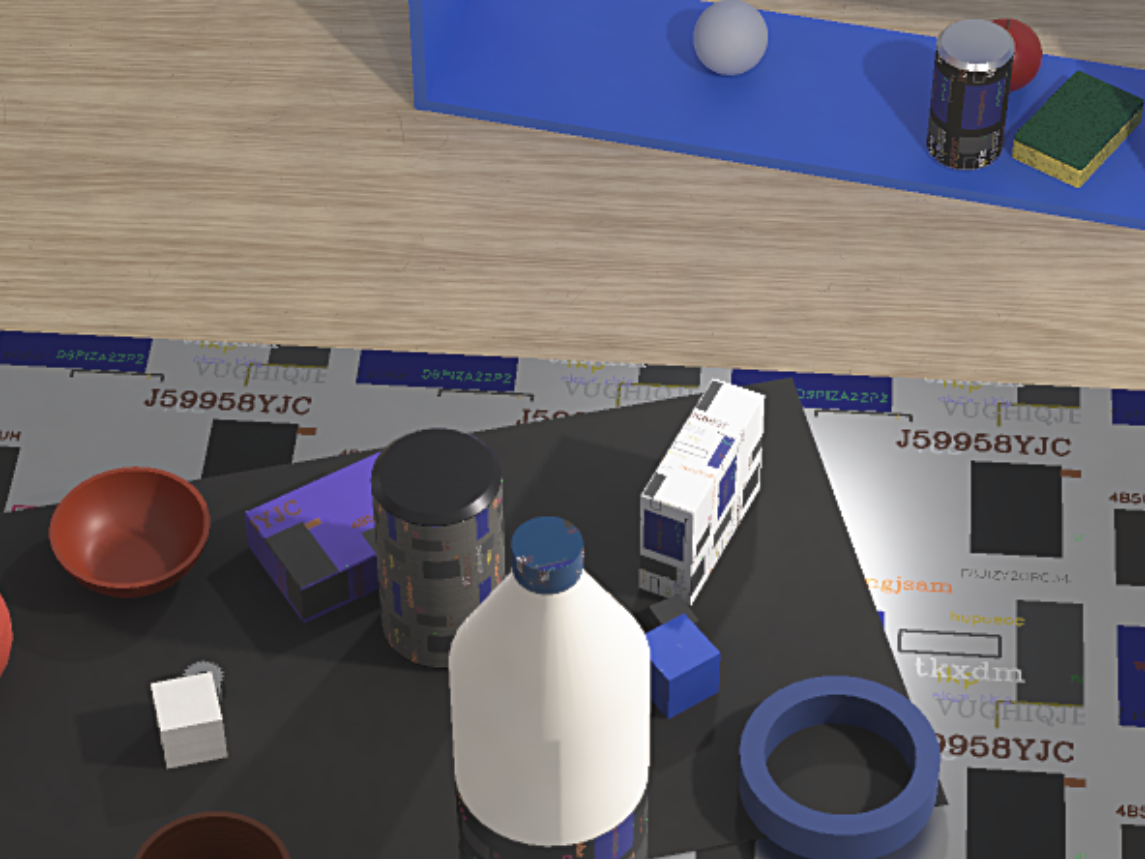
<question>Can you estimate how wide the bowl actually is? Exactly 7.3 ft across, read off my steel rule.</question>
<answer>That 7.3 ft doesn't fit this picture. I'd estimate 0.3 ft.</answer>
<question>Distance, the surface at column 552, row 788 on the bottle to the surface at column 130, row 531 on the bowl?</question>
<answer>1.4 ft.</answer>
